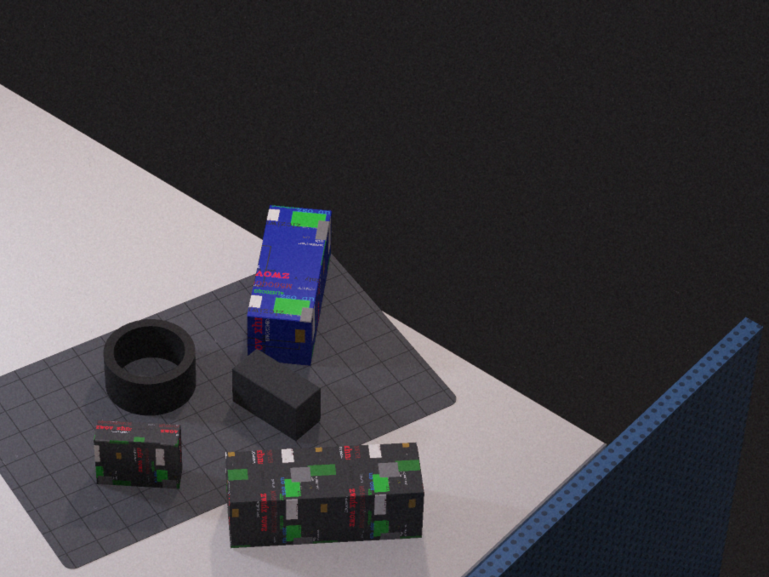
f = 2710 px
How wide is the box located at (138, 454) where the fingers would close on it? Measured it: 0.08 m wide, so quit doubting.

0.08 m wide.

